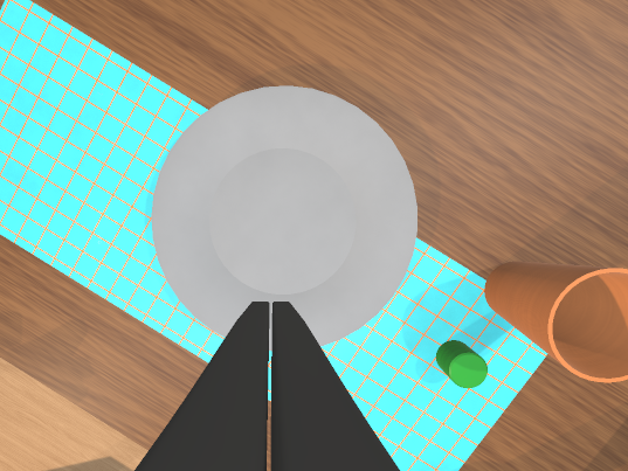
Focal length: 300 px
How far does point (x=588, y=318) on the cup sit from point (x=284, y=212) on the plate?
It's about 27 cm.

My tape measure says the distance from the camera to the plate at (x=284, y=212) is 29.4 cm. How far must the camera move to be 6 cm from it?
That would be 23.4 cm.

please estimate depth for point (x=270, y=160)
That's 28.8 cm.

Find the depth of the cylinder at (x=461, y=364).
It's 29.8 cm away.

